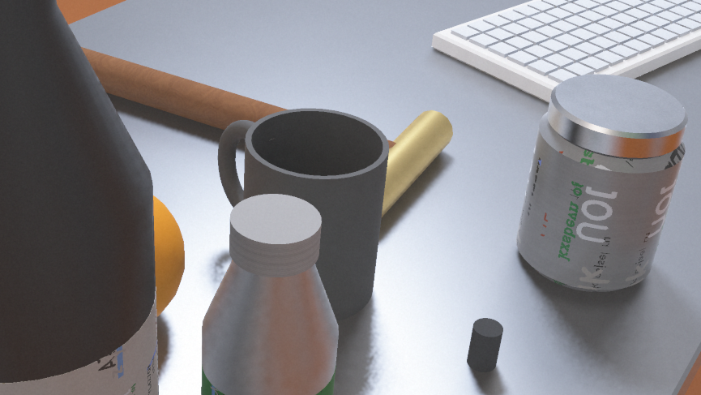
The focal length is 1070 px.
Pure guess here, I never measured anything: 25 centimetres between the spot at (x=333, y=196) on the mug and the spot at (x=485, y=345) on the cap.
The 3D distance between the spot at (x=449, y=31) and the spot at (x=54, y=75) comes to 61.2 centimetres.
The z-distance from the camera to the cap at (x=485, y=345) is 51.2 centimetres.
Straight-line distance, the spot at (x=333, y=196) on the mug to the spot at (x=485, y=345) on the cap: 10.2 centimetres.
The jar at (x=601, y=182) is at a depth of 54.3 centimetres.
